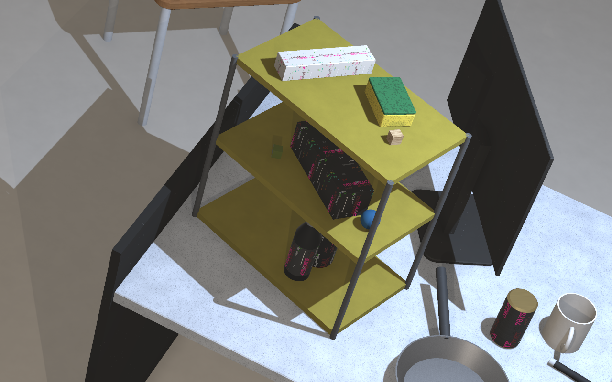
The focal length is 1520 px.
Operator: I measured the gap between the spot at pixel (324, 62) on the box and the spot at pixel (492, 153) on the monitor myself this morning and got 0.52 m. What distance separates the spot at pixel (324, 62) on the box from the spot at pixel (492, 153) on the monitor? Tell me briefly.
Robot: It comes to 0.52 m.
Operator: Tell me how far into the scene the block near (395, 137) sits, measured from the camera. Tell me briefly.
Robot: 3.17 m from the camera.
